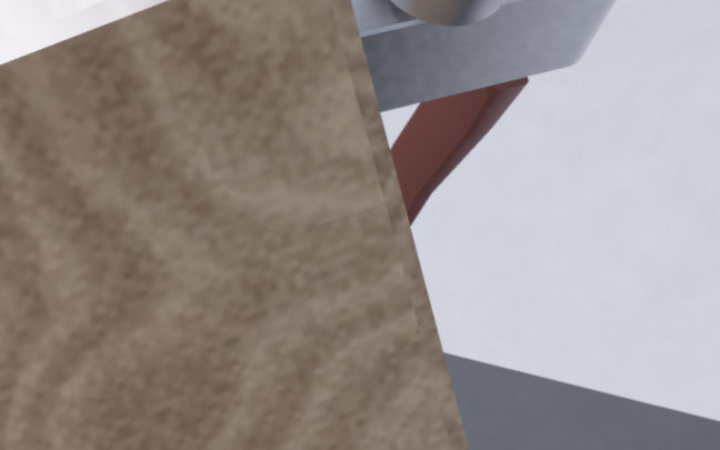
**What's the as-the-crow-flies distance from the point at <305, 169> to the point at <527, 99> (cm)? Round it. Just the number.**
203

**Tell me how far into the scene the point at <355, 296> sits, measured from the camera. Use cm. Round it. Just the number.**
31

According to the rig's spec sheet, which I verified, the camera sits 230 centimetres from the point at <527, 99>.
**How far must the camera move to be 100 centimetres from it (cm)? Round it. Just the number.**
130

